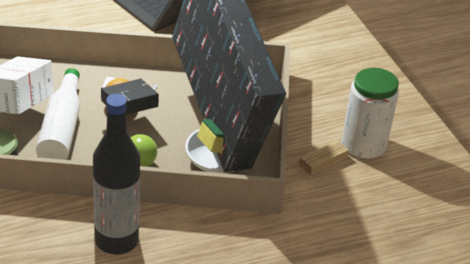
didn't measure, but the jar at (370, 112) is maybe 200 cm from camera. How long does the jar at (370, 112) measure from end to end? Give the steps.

Distance ≈ 200.3 cm
Endpoints: (361, 158), (379, 68)
Apparent size = √((379 - 361)² + (158 - 68)²) = 92 px
Focal length ≈ 1120 px
Physical size = distance × apparent size / focal length = 200.3 × 92 / 1120 = 16.5 cm
